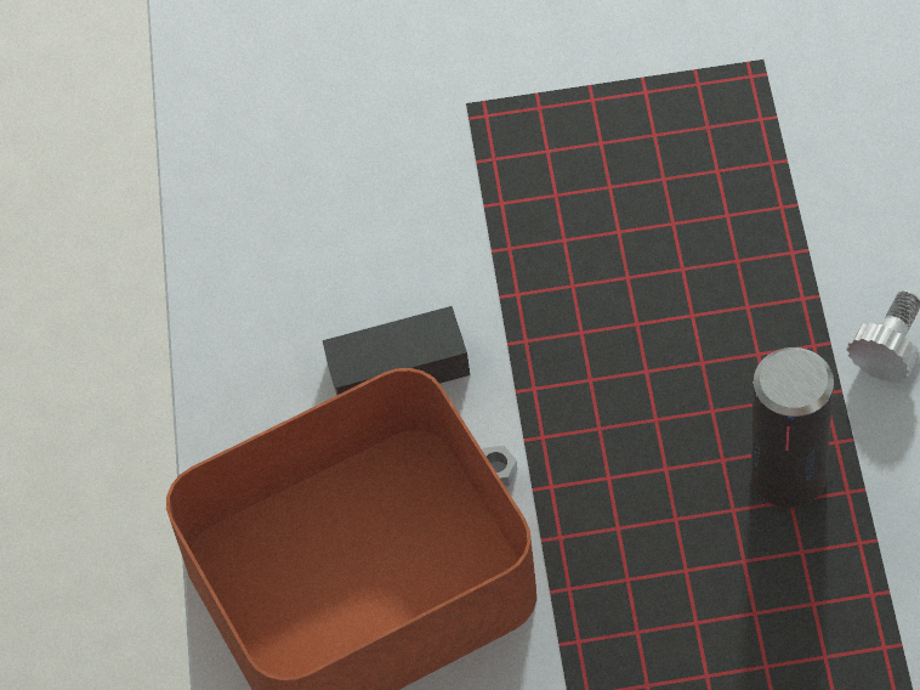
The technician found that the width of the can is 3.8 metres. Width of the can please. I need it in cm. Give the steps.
3.8 metres can't be right, so I'll go by the picture.
Distance from the camera ≈ 192.3 cm
Endpoints: (753, 426), (829, 428)
Apparent span = √((829 − 753)² + (428 − 426)²) = 76 px
Focal length ≈ 2880 px
Physical span = distance from the camera × apparent span ÷ focal length = 192.3 × 76 ÷ 2880 = 5.1 cm
